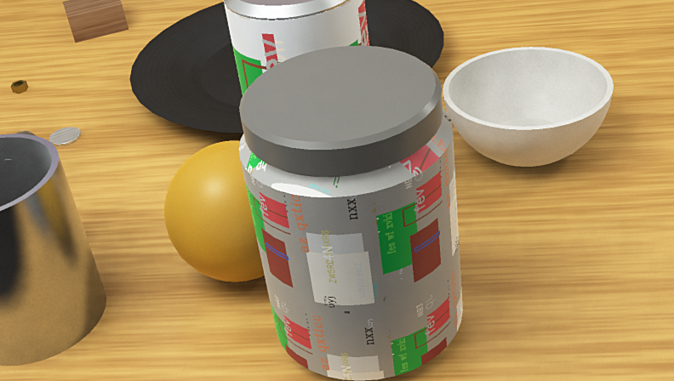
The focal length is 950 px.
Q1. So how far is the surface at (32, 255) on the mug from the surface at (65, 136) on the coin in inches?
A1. ~8in.

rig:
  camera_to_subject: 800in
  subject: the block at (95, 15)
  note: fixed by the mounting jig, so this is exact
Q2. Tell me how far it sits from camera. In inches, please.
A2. That 800in doesn't fit this picture. I'd estimate 27.9in.

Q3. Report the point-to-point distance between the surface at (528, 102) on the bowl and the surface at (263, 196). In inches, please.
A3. ~9.5in.

